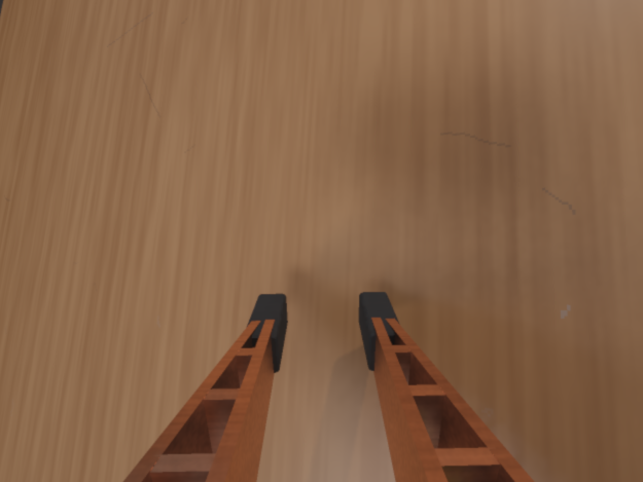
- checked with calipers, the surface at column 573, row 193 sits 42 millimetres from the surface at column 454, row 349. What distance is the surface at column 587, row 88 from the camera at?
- approx. 68 millimetres
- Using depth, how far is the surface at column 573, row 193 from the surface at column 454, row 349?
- 42 millimetres
